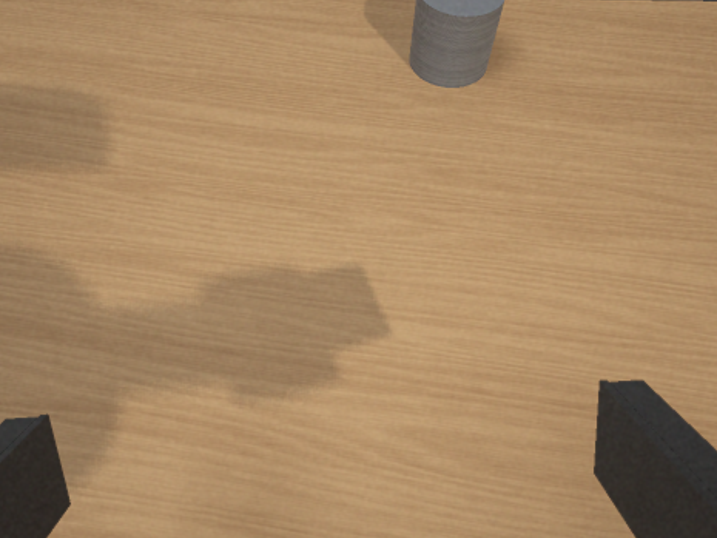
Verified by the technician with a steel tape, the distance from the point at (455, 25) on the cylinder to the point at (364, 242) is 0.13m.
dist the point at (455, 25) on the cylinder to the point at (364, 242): 0.13m
